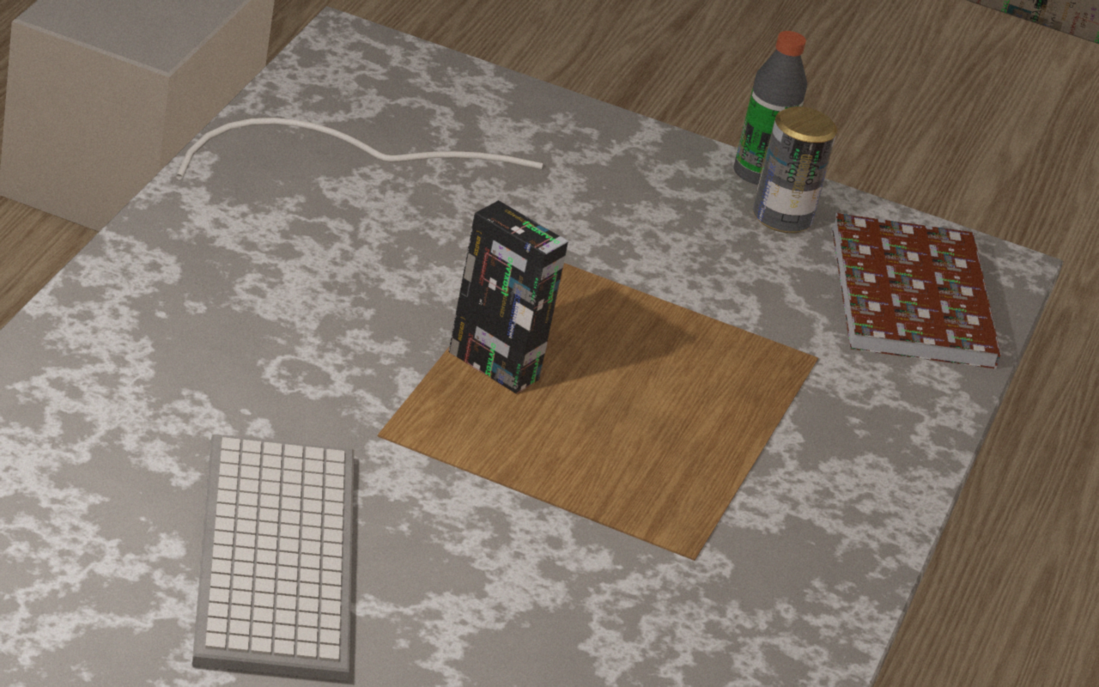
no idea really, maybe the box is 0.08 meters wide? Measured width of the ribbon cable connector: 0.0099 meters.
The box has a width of 0.09 meters.
